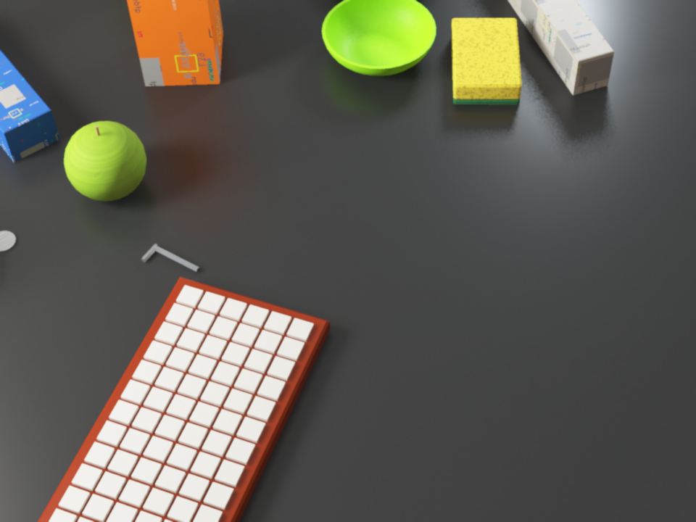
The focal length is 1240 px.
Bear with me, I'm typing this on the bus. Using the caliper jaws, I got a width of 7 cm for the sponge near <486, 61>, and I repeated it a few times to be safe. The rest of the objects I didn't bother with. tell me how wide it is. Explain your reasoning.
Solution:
Actual span = 7.0 cm (from the question)
There's nothing to calculate: the width is 7.0 cm.
